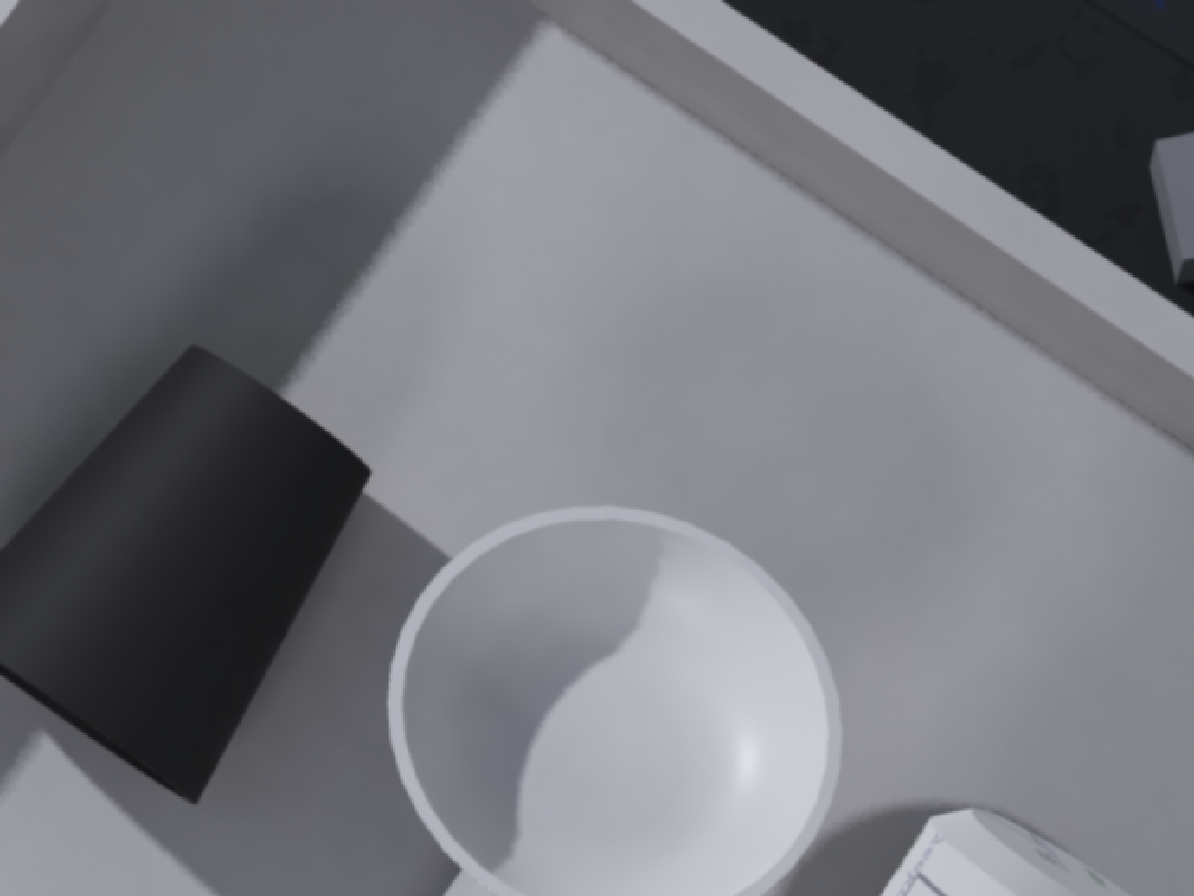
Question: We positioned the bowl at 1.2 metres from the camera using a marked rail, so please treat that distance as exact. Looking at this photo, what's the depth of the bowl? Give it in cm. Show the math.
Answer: Depth: about 120.0 cm (your figure)
Answer: 120.0 cm
